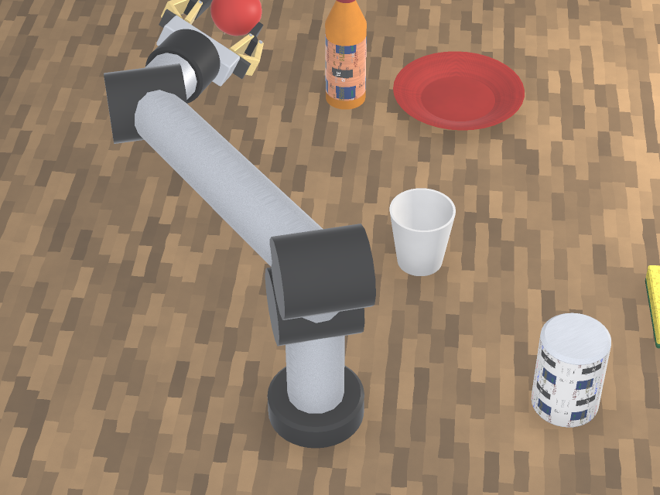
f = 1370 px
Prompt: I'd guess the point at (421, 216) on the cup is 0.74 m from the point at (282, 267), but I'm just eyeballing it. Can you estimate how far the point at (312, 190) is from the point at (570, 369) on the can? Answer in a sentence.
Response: As the crow flies, the point at (570, 369) on the can to the point at (312, 190) is 0.49 m.

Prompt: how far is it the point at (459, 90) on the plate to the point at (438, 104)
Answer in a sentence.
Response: The direct distance between the point at (459, 90) on the plate and the point at (438, 104) works out to 0.04 m.

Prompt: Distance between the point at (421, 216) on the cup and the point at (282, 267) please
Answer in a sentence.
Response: The direct distance between the point at (421, 216) on the cup and the point at (282, 267) works out to 0.45 m.

